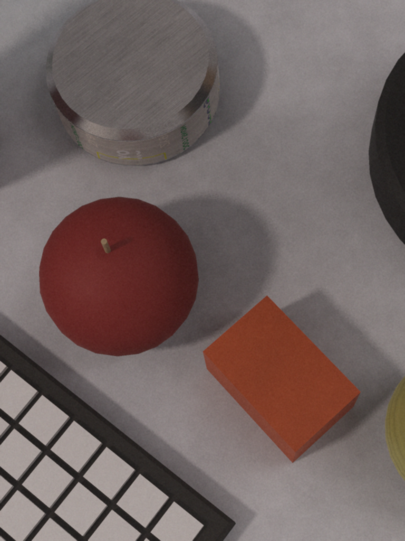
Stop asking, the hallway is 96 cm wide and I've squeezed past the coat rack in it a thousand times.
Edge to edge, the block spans 6.1 cm.
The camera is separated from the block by 39 cm.
